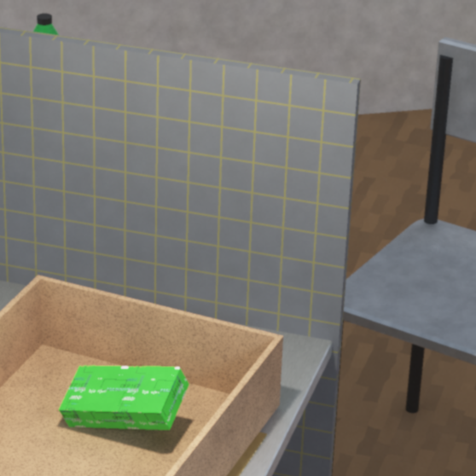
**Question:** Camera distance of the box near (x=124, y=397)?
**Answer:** approximately 2.79 metres

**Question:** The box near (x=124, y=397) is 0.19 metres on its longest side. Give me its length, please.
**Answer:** 0.19 metres

